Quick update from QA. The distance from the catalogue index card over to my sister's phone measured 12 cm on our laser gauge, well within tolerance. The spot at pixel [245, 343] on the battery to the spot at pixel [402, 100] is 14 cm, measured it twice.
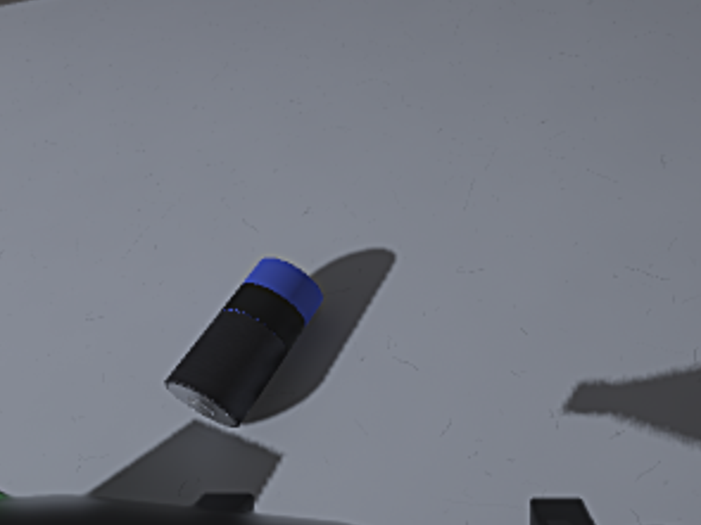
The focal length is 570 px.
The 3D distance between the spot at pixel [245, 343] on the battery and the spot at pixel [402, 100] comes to 14 cm.
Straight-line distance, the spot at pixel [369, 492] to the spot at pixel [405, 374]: 3.2 cm.
